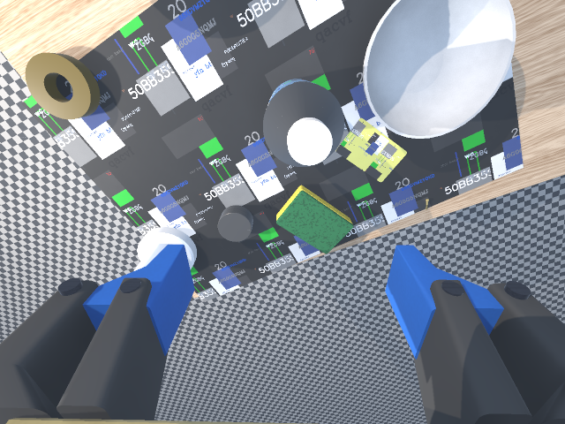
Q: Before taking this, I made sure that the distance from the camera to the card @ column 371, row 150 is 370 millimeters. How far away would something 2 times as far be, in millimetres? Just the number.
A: 740
